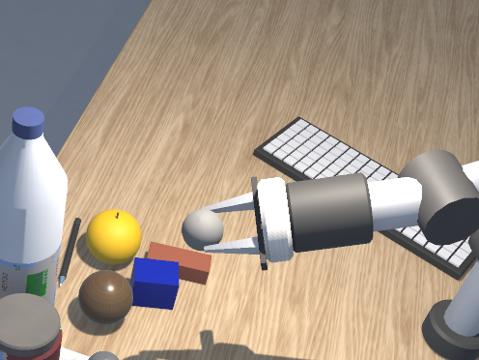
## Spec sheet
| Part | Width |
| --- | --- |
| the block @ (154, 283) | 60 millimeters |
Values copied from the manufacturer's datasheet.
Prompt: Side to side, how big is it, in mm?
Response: From what you told me, 60 millimeters.

